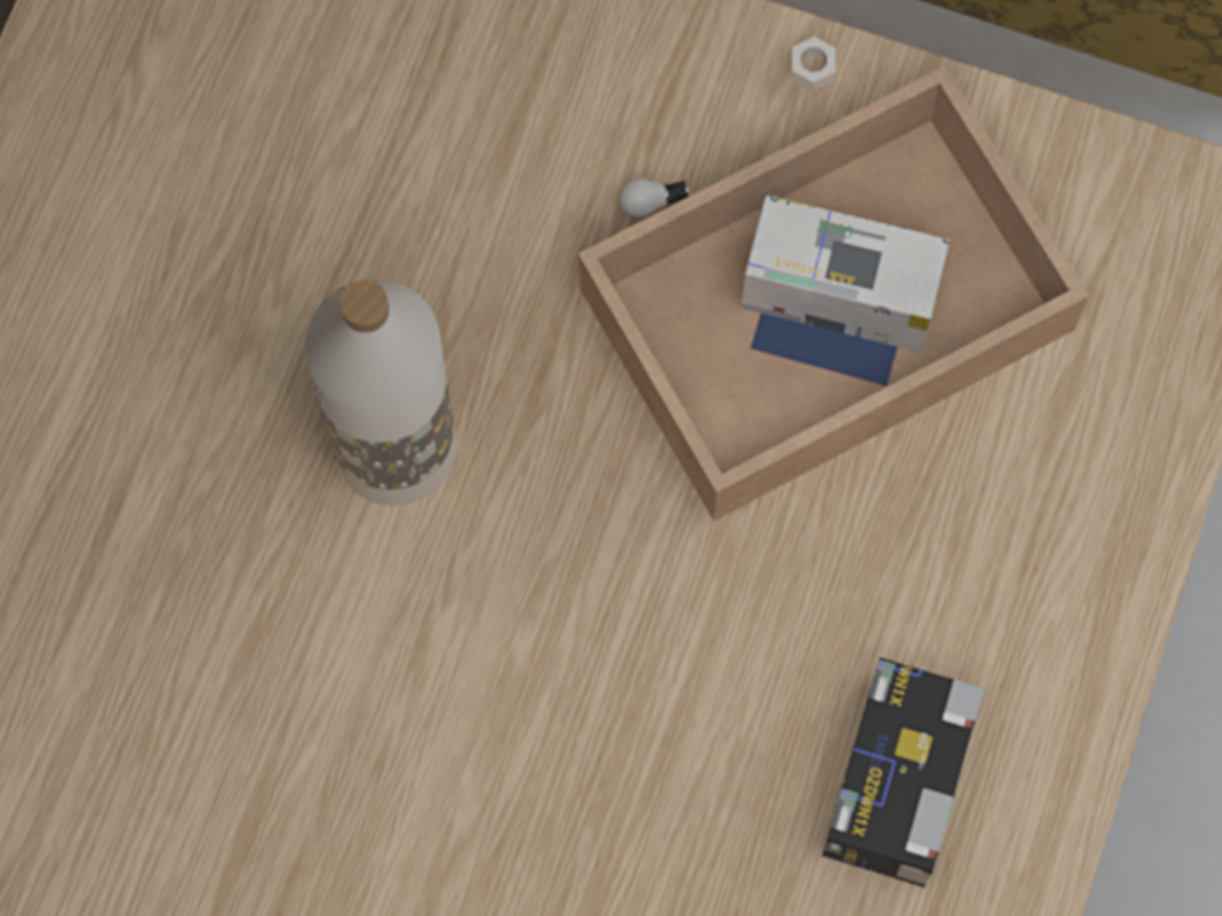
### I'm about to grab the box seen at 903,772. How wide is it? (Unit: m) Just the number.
0.07

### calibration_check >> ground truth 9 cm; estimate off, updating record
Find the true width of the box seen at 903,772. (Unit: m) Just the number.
0.09

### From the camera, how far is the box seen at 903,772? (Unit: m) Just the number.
2.78

